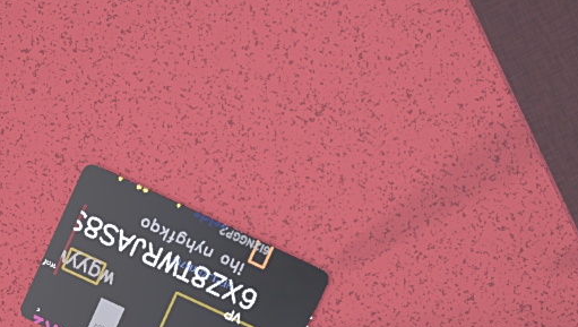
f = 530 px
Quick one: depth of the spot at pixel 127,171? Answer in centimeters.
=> 17.5 cm
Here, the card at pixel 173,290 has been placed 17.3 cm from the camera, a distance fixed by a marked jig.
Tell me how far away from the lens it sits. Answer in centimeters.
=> 17.3 cm
